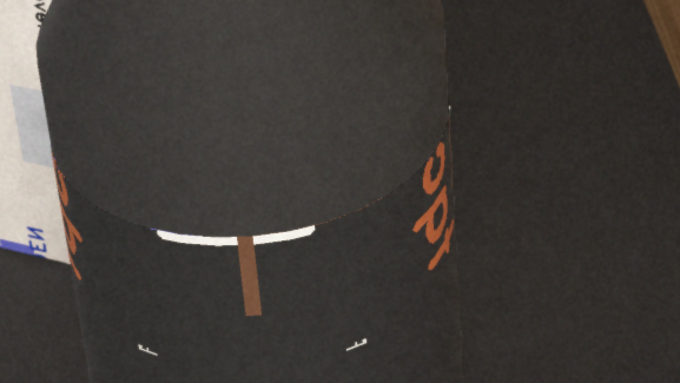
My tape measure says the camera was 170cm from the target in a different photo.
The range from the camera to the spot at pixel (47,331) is 49.4cm.
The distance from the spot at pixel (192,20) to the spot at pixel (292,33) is 1.4cm.
